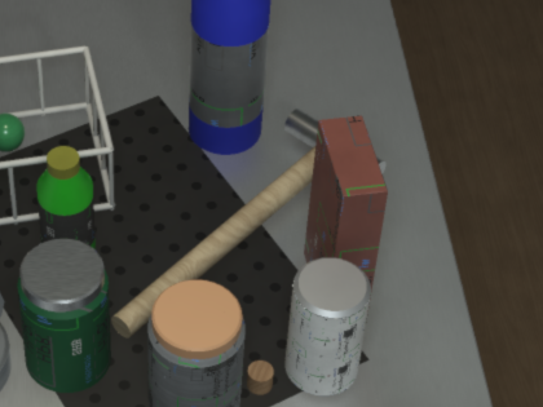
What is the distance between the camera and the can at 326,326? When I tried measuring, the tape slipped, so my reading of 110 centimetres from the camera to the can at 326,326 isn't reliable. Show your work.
True size: about 6.4 cm
Endpoints: (290, 320), (364, 332)
Size in pixels = sqrt((364 - 290)^2 + (332 - 320)^2) = 75 px
Focal length: about 1550 px
Depth = focal length * true size / size in pixels = 1550 * 6.4 / 75 = 132.3 cm
